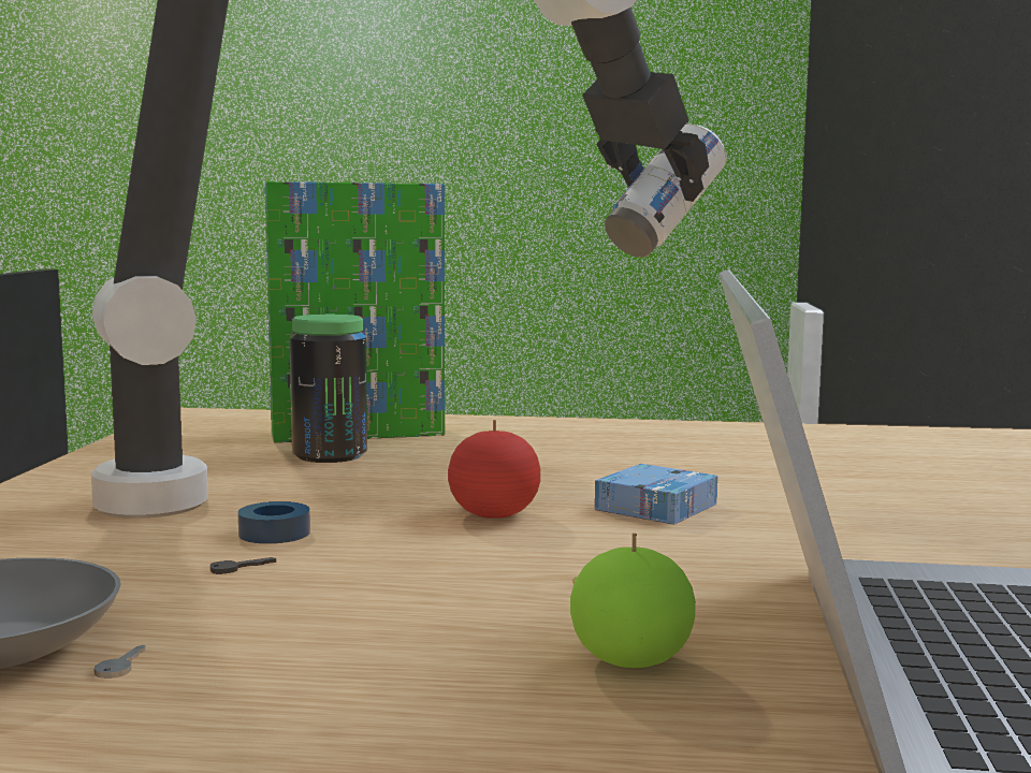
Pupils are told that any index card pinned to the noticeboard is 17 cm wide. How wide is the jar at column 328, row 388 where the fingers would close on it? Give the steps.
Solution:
Depth ~ 113.7 cm
Edge pixels: (291, 389), (366, 387)
Size in pixels = sqrt((366 - 291)**2 + (389 - 387)**2) = 75 px
Focal length ~ 1130 px
True size = depth * size in pixels / focal length = 113.7 * 75 / 1130 = 7.5 cm
